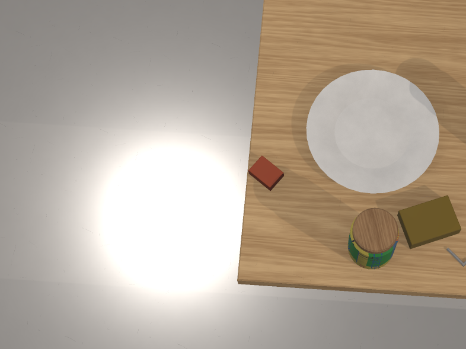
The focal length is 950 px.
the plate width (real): 21 cm.
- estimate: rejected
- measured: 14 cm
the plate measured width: 14 cm.
